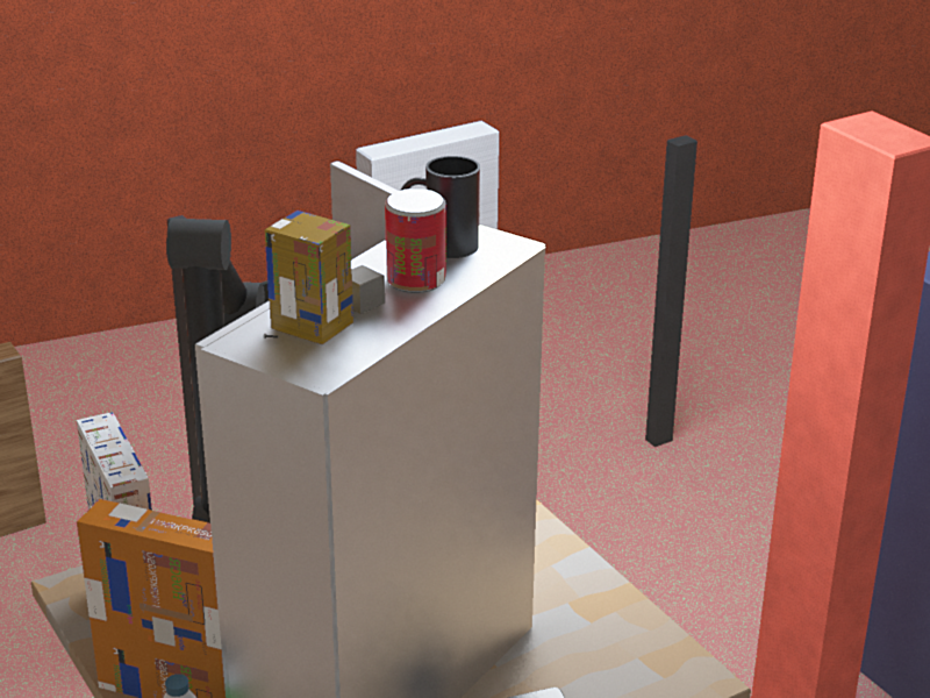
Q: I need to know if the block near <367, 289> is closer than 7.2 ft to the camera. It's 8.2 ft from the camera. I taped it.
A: No.
